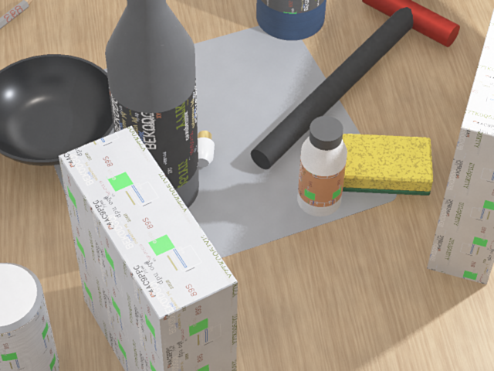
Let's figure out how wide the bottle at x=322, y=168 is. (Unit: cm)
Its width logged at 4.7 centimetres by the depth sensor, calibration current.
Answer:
No need to estimate: it's 4.7 centimetres.
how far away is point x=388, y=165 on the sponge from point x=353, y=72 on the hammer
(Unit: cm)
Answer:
Straight line: 14.5 centimetres.
